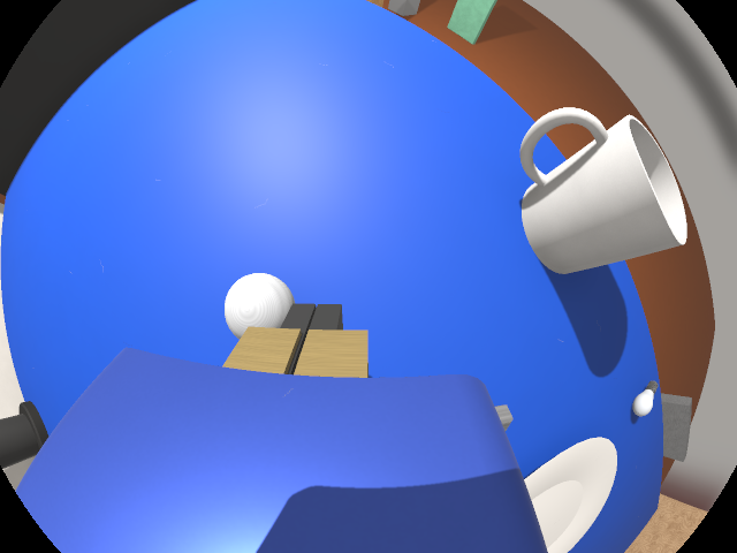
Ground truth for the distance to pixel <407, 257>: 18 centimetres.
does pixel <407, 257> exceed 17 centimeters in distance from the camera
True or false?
True
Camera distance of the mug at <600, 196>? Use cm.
10.9 centimeters
